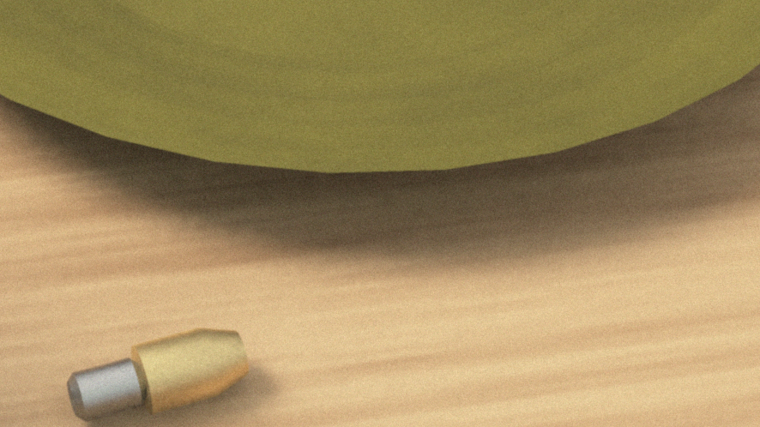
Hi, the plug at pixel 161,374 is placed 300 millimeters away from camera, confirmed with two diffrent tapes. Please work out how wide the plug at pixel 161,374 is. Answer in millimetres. 13 millimeters.
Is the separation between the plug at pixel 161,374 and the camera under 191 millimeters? No.
